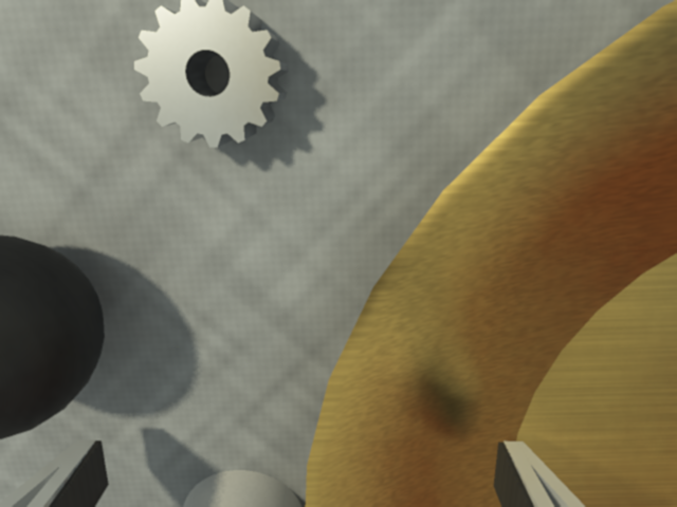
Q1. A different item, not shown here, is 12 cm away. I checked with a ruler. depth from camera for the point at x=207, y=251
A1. About 12.2 cm.

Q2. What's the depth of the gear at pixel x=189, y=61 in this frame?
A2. About 9.6 cm.

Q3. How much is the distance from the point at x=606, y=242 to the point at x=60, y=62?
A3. About 12.6 cm.

